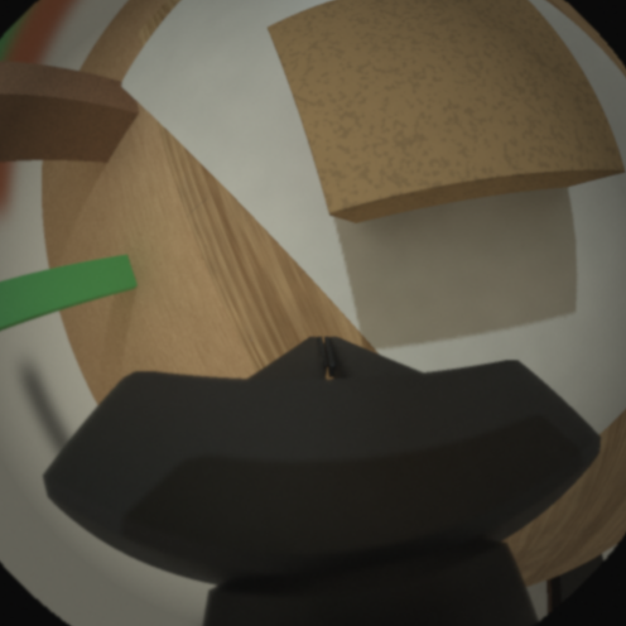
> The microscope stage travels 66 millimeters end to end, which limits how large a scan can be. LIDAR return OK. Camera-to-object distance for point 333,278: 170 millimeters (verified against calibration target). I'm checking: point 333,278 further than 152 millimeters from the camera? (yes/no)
yes
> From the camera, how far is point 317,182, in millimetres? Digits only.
153
